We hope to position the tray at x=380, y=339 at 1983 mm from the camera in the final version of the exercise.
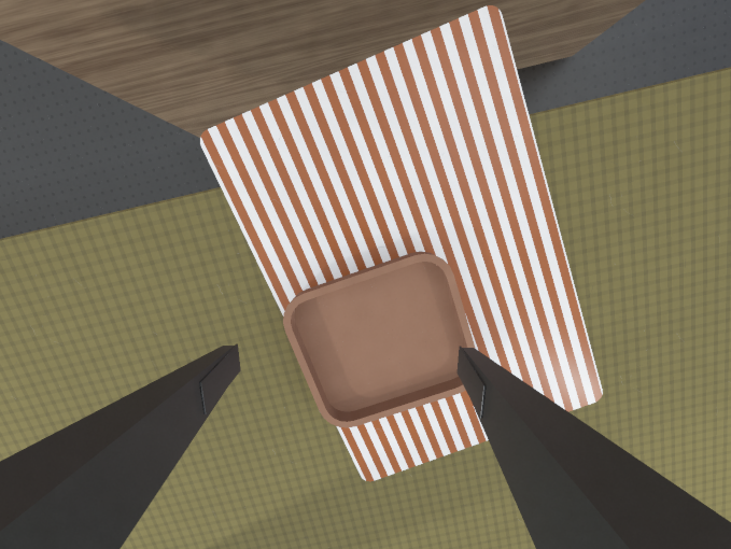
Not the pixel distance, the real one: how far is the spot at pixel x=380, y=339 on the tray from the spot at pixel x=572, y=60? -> 1350 mm
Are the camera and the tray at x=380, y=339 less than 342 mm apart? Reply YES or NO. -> YES
